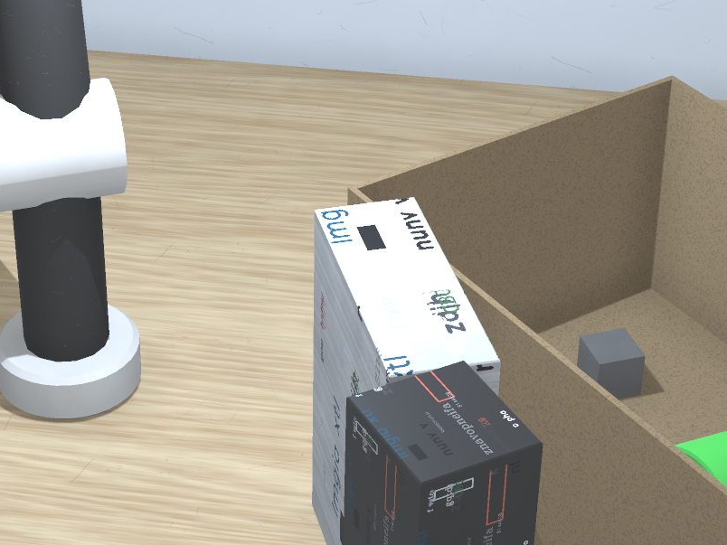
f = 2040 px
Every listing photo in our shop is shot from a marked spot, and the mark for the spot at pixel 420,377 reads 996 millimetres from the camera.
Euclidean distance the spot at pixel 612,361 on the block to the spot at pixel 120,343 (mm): 321
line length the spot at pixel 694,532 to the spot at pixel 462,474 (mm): 171
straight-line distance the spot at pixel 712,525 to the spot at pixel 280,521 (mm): 312
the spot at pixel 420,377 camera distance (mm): 996
